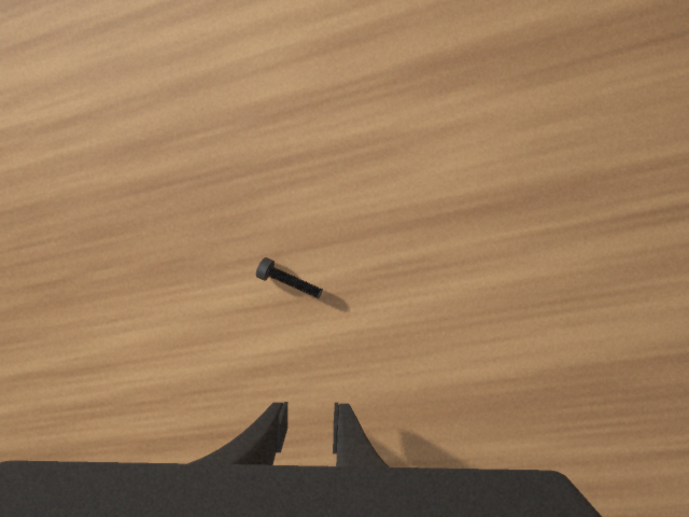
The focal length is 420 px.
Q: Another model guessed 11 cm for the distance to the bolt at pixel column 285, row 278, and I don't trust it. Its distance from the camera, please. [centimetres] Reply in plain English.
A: Around 13.9 cm.
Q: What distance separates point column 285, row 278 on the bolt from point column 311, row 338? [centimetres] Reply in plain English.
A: Roughly 2.4 cm.
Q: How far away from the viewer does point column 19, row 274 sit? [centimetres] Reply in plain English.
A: It's 16.5 cm away.
